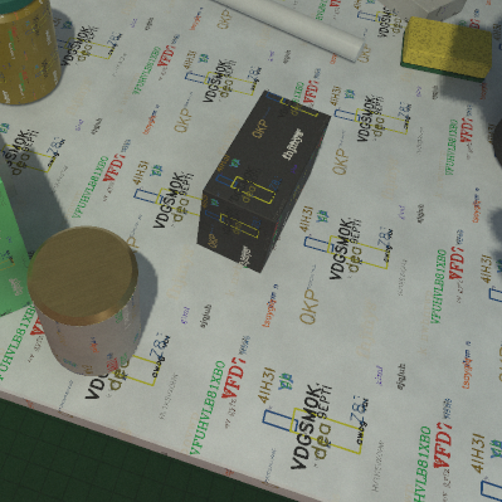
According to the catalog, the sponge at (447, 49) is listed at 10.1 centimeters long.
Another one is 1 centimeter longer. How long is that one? 11.1 centimeters
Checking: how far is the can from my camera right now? about 44.5 centimeters
